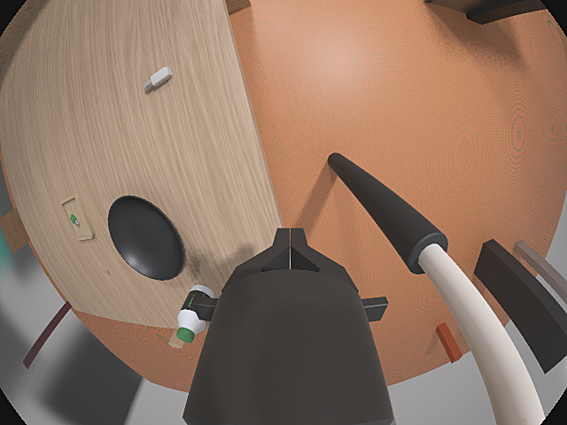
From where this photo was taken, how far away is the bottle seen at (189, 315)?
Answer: 289 mm
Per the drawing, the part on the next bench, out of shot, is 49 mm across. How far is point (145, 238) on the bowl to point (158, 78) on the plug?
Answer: 265 mm
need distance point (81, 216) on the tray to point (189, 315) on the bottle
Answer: 336 mm
